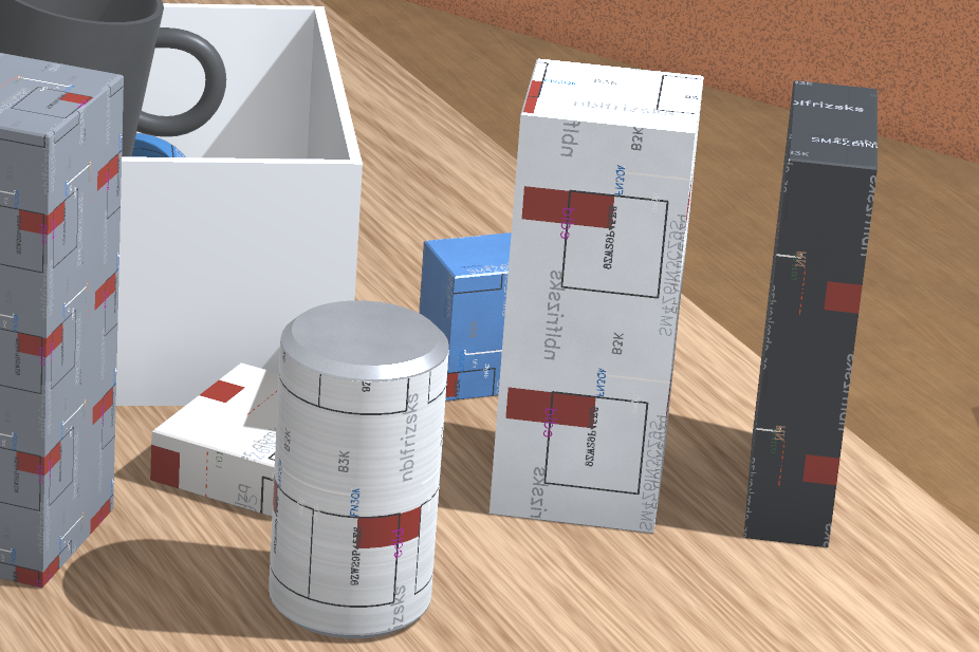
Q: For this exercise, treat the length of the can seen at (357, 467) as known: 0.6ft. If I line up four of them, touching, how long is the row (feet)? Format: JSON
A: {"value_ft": 2.4}
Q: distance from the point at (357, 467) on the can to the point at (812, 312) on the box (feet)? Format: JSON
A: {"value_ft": 1}
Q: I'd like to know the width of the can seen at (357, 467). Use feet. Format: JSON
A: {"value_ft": 0.3}
